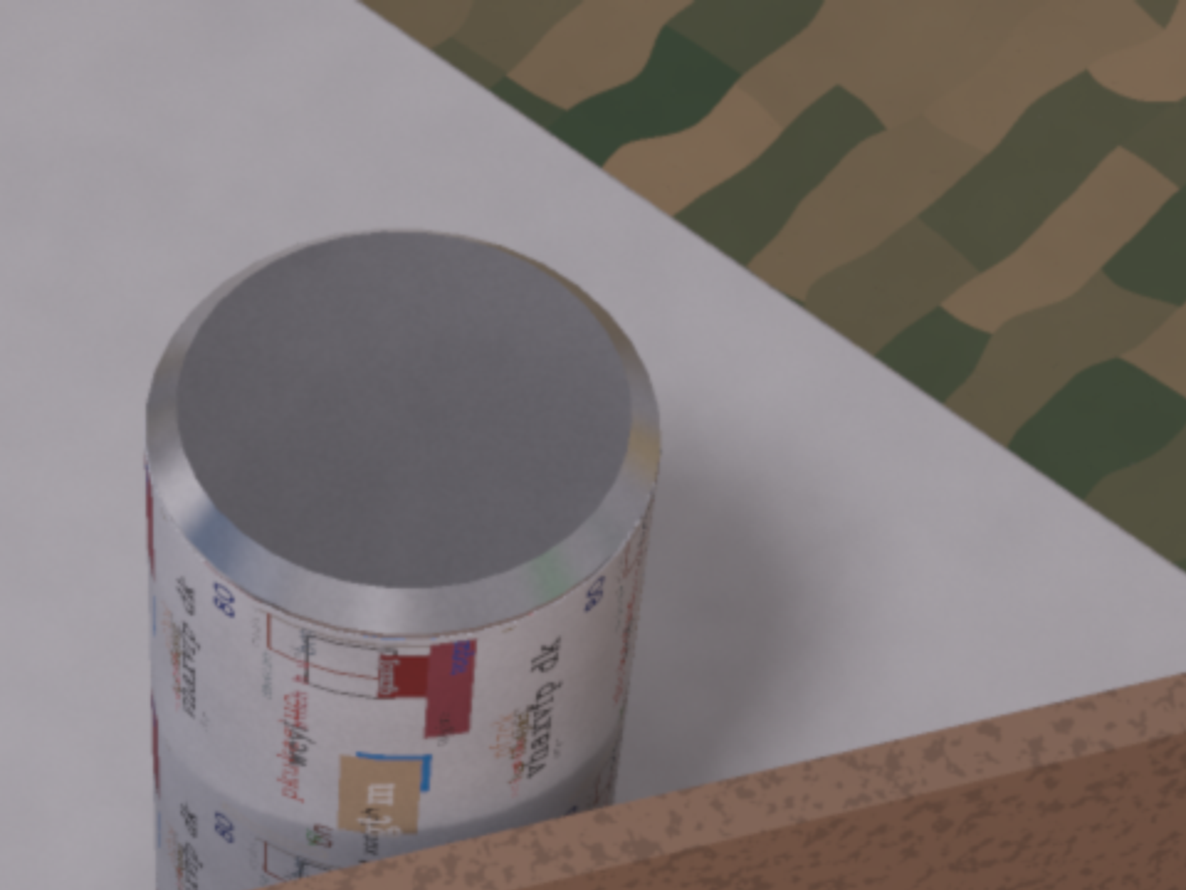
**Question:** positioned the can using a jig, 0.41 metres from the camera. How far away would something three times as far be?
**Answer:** 1.23 metres.

